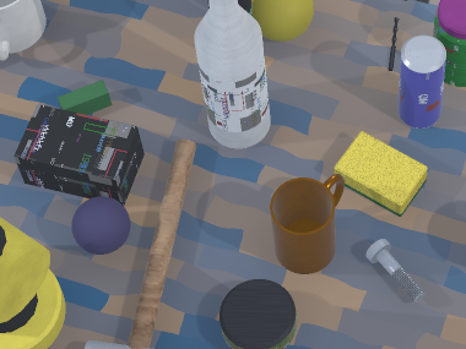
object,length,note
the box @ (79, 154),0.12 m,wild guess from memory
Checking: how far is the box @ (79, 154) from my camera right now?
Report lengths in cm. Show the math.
True size: about 13.9 cm
Edge pixels: (21, 141), (138, 168)
Apparent size = sqrt((138 - 21)^2 + (168 - 141)^2) = 120 px
Focal length: about 1420 px
Depth = focal length * true size / apparent size = 1420 * 13.9 / 120 = 164.5 cm
